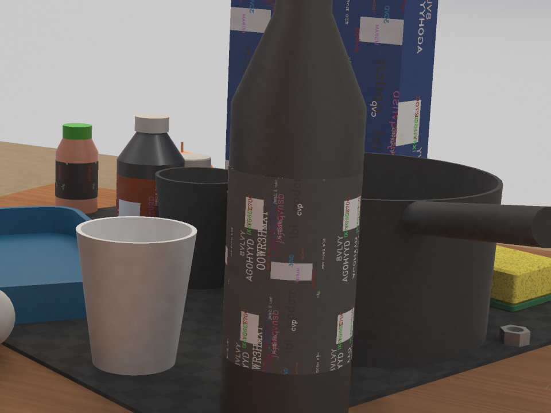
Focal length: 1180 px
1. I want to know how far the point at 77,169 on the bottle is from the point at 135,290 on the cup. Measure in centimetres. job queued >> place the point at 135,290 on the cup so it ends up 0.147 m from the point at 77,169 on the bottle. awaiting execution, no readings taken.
49.2 cm
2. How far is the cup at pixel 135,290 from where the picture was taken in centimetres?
73.7 cm
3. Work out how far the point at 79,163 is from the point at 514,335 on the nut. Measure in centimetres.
53.5 cm
